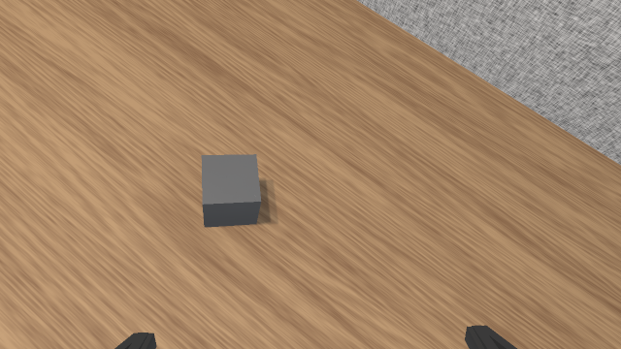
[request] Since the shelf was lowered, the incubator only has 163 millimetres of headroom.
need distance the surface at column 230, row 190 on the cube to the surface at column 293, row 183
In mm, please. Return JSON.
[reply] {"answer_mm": 55}
